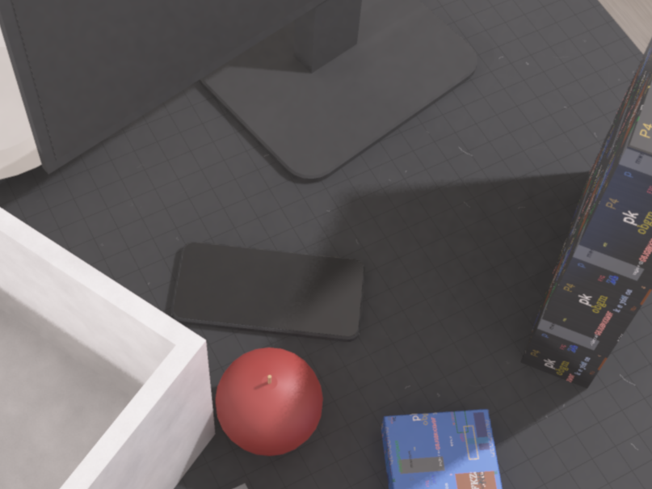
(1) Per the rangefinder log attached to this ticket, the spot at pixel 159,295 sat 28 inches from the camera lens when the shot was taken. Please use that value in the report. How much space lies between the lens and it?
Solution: 28 inches
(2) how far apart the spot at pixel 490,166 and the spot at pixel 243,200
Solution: 6.6 inches
